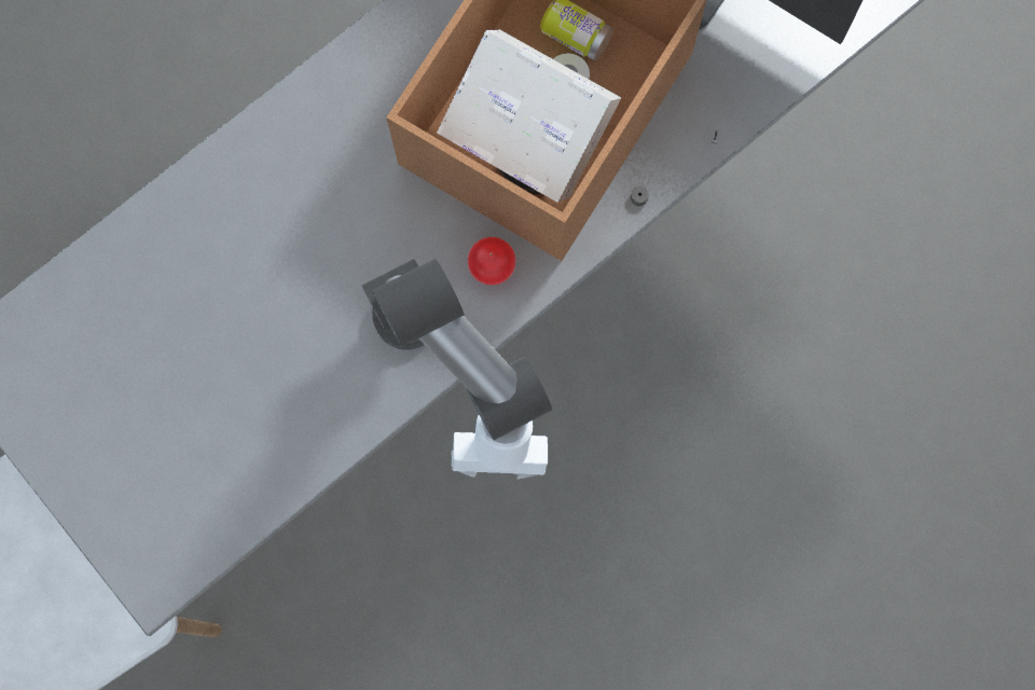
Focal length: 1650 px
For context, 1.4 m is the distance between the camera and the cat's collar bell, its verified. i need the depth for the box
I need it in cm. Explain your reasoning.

True size ≈ 21.9 cm
Endpoints: (462, 79), (592, 151)
Size in the image = sqrt((592 - 462)^2 + (151 - 79)^2) = 149 px
Distance = focal length * true size / size in the image = 1650 * 21.9 / 149 = 242.5 cm
